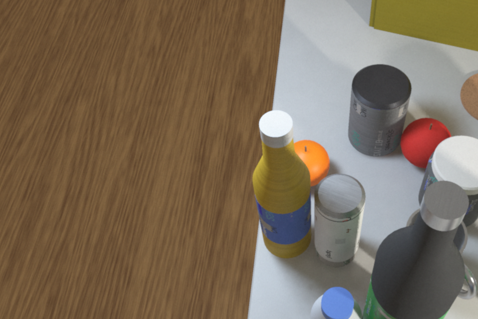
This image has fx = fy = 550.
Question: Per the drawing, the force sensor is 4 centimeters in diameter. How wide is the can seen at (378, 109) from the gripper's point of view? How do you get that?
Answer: Distance ≈ 68.8 cm
Edges: (349, 108), (406, 112)
Size in pixels = √((406 − 349)² + (112 − 108)²) = 57 px
True size = distance × size in pixels ÷ focal length = 68.8 × 57 ÷ 550 = 7.1 cm
